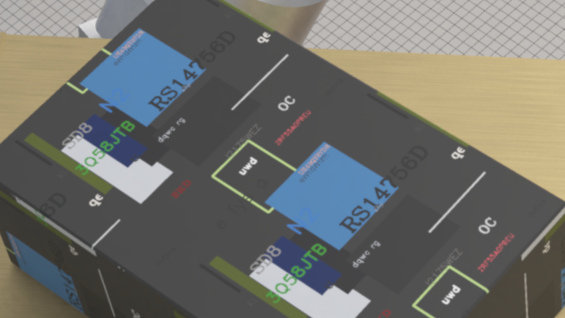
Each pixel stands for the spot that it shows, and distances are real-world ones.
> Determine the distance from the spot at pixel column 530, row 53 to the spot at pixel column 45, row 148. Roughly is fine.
approx. 194 cm
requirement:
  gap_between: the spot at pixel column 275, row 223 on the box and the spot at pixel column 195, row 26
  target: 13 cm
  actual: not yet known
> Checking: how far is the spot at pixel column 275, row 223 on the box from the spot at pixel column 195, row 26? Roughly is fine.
approx. 9 cm
